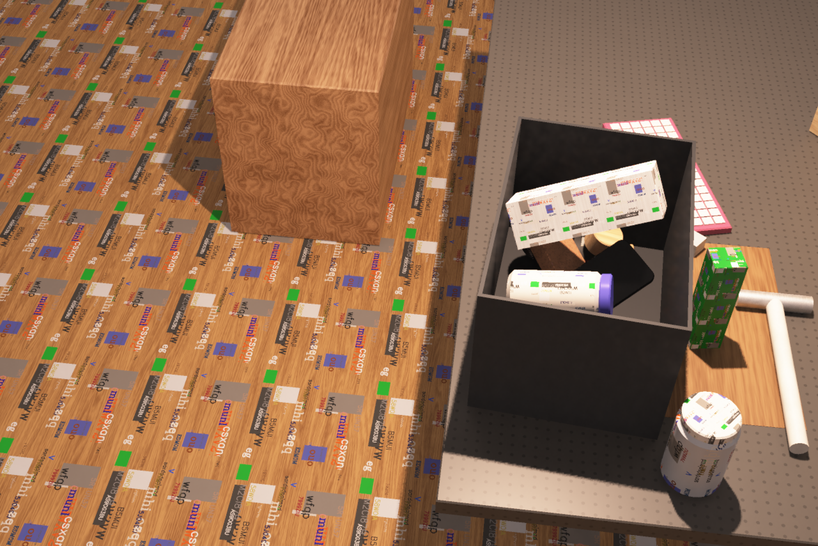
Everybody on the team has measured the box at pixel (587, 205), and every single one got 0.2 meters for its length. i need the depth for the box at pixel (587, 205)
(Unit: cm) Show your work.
Physical span ≈ 20.0 cm (your figure)
Edge pixels: (510, 224), (662, 188)
Apparent span = √((662 − 510)² + (224 − 188)²) = 156 px
Focal length ≈ 1020 px
Depth = focal length × physical span ÷ apparent span = 1020 × 20.0 ÷ 156 = 130.8 cm
